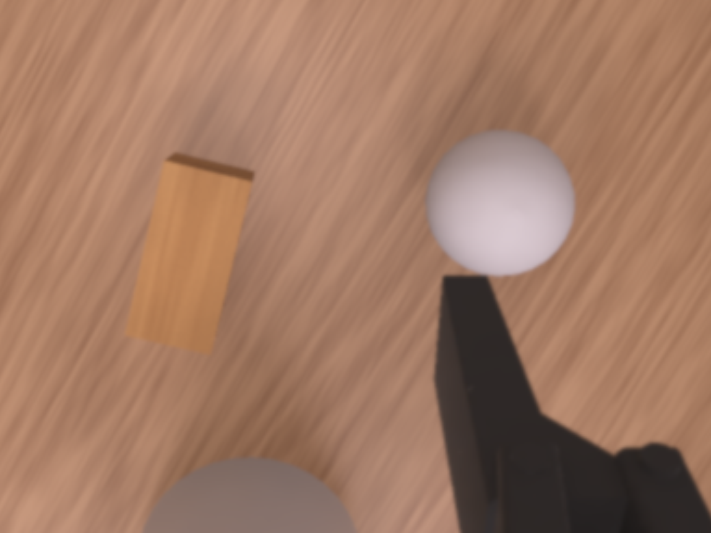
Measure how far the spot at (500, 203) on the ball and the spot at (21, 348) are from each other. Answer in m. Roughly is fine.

Around 0.15 m

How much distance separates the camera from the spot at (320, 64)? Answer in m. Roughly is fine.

Around 0.26 m

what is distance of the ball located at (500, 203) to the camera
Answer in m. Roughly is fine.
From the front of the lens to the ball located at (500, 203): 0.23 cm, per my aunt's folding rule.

0.23 cm can't be right. It looks like about 0.23 m.

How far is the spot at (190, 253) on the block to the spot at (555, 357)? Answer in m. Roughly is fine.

Around 0.12 m

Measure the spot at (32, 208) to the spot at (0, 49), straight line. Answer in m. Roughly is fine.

Around 0.05 m

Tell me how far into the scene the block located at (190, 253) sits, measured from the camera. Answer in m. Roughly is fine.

Around 0.24 m

